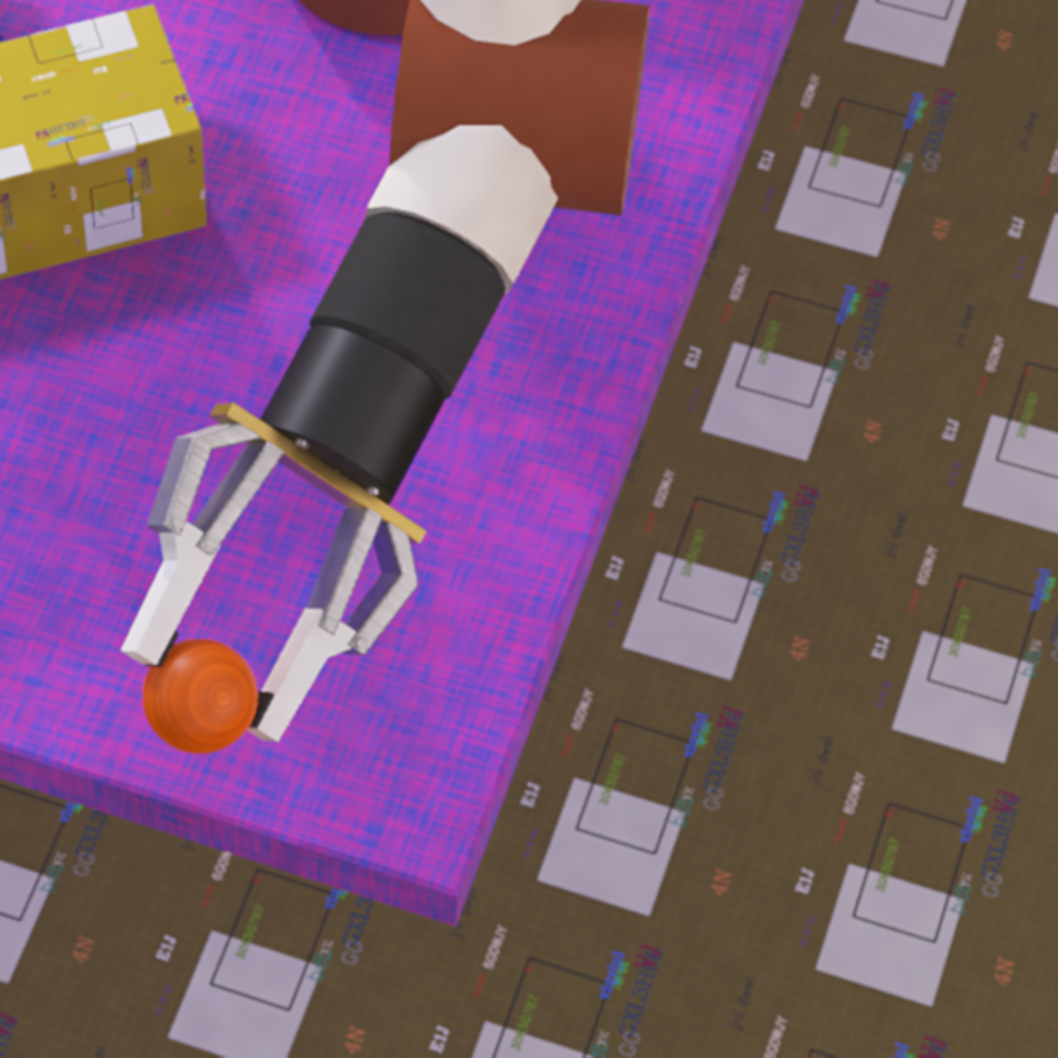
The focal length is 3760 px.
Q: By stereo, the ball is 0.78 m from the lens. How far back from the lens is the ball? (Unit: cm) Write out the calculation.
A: Distance: about 78.0 cm (as stated)
Answer: 78.0 cm
